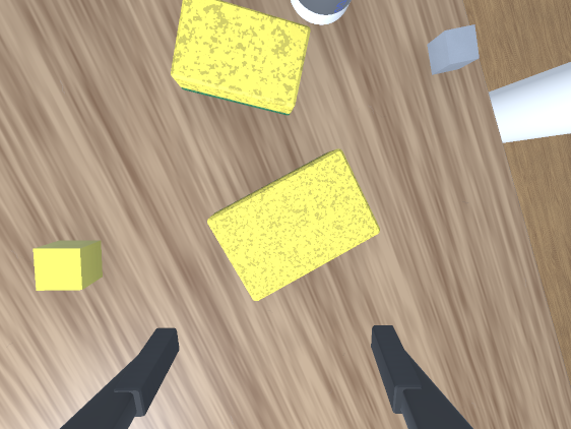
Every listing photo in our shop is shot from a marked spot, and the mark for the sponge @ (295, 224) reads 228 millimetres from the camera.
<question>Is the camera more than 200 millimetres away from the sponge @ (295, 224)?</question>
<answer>yes</answer>
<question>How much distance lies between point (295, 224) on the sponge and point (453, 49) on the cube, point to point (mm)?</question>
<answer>180</answer>
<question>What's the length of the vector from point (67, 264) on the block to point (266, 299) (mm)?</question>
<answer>148</answer>
